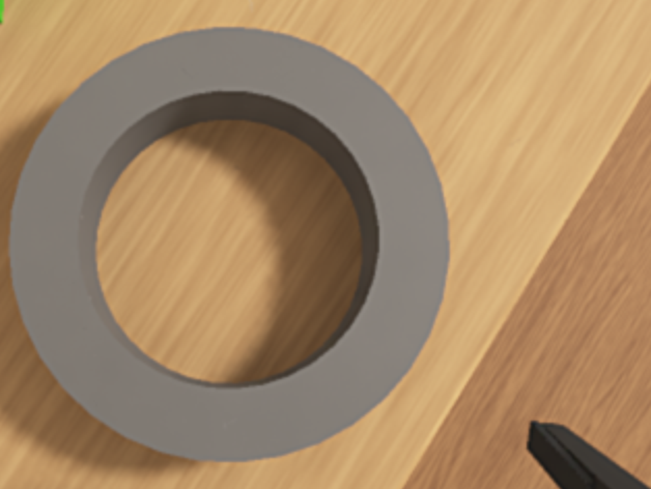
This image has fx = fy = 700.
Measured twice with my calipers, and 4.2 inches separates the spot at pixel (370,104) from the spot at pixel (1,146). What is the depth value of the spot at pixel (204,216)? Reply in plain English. Depth: 7.8 inches.
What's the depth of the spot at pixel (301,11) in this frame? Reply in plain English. 8.3 inches.
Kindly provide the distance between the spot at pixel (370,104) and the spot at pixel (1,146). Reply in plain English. 4.2 inches
